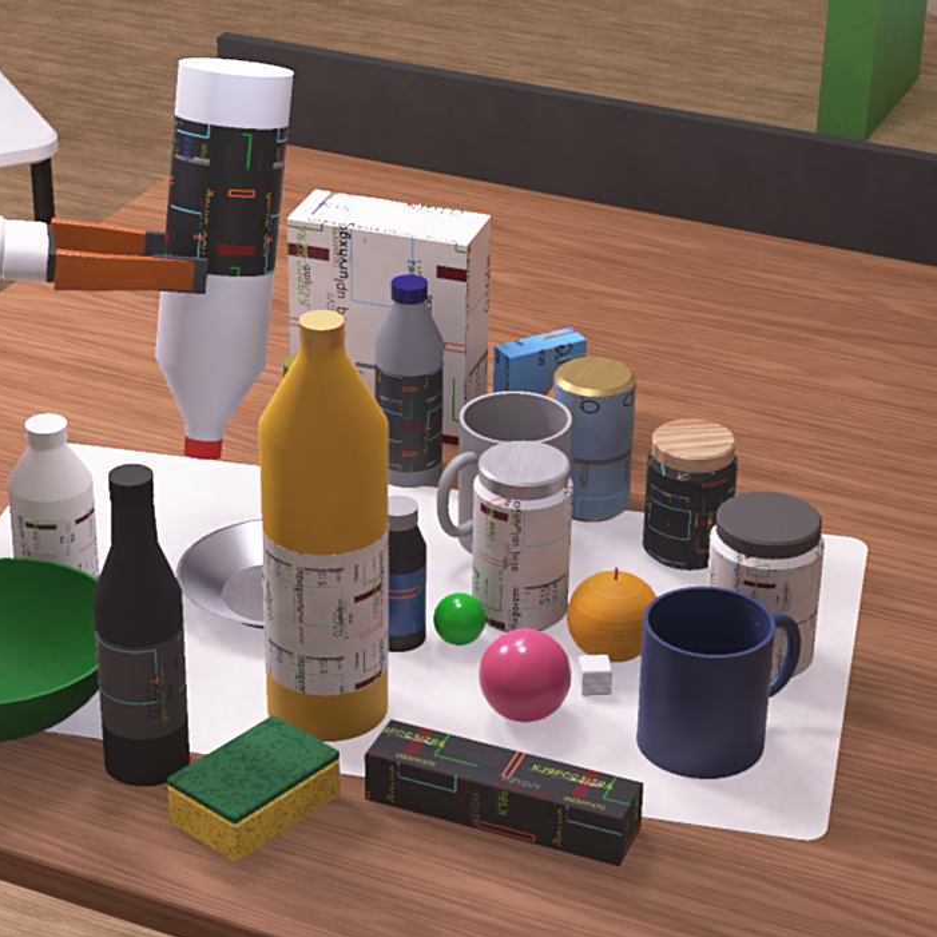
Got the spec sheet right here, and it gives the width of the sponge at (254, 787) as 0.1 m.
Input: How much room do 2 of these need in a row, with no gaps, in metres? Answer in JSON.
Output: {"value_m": 0.2}
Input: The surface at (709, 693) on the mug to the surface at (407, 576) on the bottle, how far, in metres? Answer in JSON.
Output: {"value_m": 0.35}
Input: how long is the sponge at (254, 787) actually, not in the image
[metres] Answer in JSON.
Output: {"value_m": 0.15}
